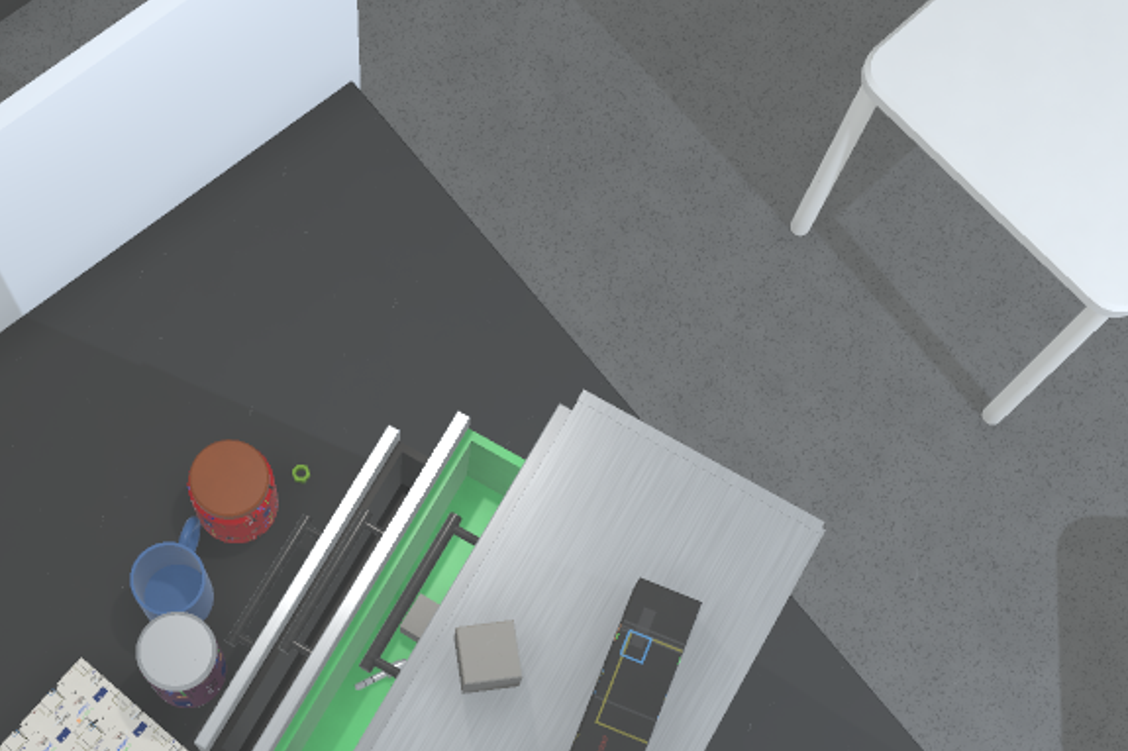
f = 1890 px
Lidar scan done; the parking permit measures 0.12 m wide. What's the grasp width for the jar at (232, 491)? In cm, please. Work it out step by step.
Distance from the camera ~ 177.1 cm
Edges: (193, 504), (271, 478)
Apparent size = sqrt((271 - 193)**2 + (504 - 478)**2) = 82 px
True size = distance from the camera * apparent size / focal length = 177.1 * 82 / 1890 = 7.7 cm
